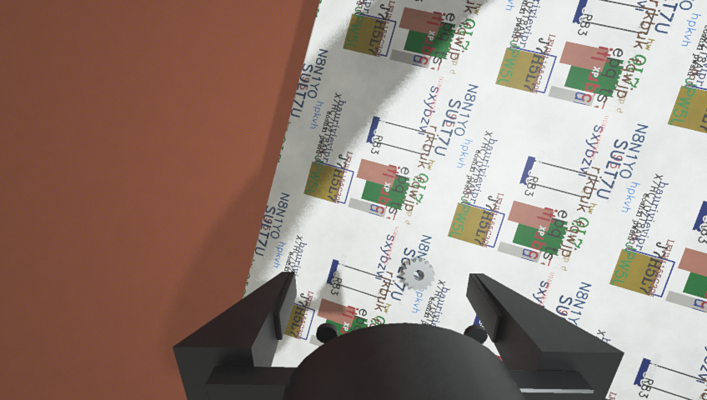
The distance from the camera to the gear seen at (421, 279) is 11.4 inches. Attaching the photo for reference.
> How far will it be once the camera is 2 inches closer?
Going by the figure you gave, it's 9.4 inches.
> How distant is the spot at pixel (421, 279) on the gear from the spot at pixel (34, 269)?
I get 75.5 inches.
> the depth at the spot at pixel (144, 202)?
That's 48.4 inches.
